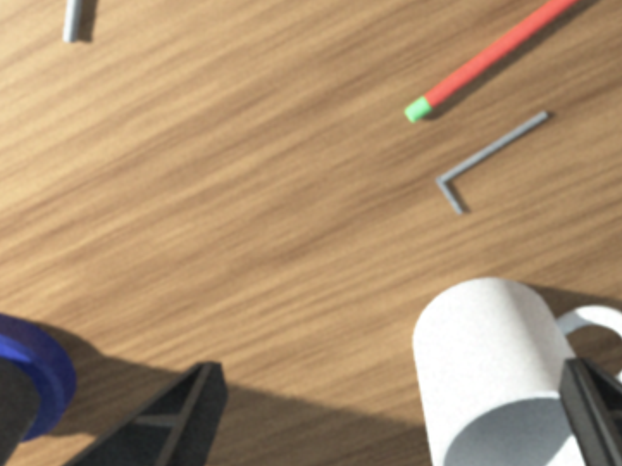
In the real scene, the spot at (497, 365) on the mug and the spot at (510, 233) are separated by 3.4 inches, point to point.
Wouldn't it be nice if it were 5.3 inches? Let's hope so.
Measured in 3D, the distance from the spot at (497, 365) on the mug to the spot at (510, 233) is 3.4 inches.
